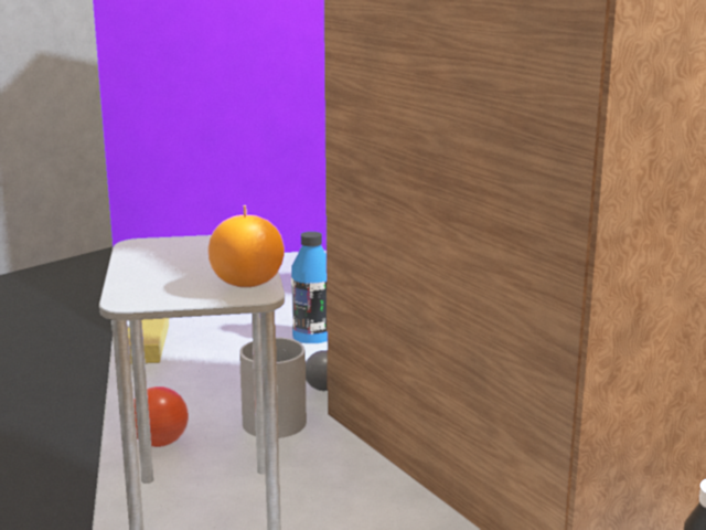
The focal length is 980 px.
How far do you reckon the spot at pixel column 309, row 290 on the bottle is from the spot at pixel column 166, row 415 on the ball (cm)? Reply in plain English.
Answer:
33.9 centimeters or so.
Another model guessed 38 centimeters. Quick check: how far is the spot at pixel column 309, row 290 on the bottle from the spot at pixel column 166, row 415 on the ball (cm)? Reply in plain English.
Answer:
Looks like 33.9 centimeters.
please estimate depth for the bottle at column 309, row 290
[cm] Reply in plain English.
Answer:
About 134.8 centimeters.
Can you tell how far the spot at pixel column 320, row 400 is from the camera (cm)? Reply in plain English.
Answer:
121 centimeters from the camera.
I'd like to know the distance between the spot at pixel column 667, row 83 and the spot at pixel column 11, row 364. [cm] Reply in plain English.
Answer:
305.1 centimeters or so.
